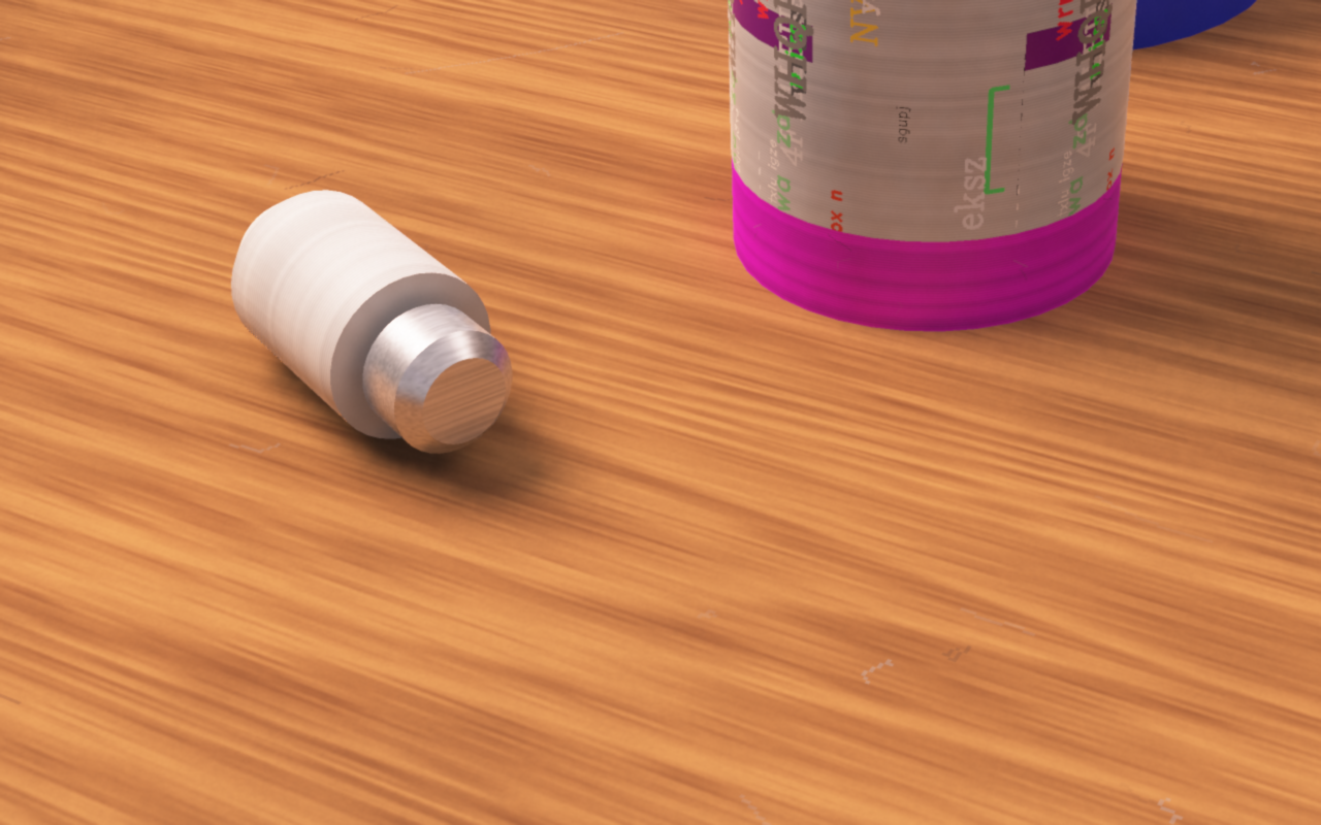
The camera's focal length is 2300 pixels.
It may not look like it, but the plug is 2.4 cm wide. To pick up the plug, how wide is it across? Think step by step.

Actual span ≈ 2.4 cm (your figure)
So the width is 2.4 cm.
